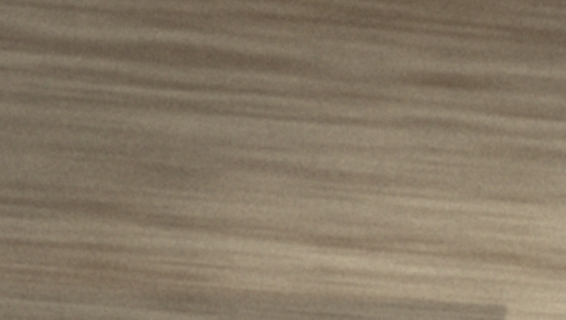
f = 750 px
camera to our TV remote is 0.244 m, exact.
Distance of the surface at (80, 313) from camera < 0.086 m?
No.
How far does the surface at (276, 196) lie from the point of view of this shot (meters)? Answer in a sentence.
Along the camera's viewing axis, the surface at (276, 196) is 0.117 m out.
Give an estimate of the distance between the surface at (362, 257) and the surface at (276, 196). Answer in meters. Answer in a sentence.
The direct distance between the surface at (362, 257) and the surface at (276, 196) works out to 0.018 m.
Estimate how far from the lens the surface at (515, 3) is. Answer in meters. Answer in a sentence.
The z-distance from the camera to the surface at (515, 3) is 0.098 m.
